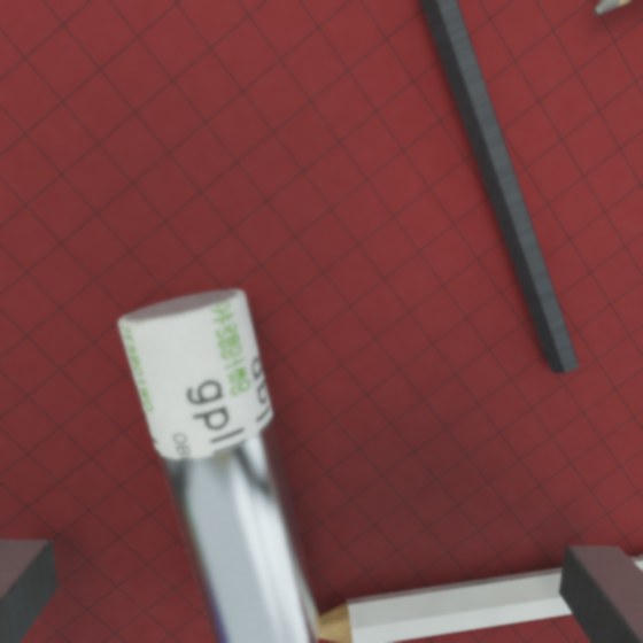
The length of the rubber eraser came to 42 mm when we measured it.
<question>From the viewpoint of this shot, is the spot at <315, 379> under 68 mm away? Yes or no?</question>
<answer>No</answer>
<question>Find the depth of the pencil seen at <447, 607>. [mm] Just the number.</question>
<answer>104</answer>
